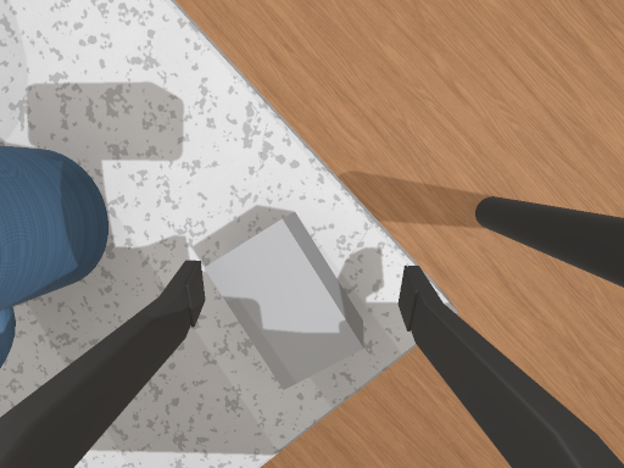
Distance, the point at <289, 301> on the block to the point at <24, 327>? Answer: 14.7 cm.
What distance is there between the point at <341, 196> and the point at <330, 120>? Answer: 93.9 cm.
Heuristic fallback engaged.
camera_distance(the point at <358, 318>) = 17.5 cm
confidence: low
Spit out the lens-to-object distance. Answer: 16.2 cm.
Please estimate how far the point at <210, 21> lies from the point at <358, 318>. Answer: 112.9 cm.
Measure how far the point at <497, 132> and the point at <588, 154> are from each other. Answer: 23.5 cm.
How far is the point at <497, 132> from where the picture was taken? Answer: 99.8 cm.
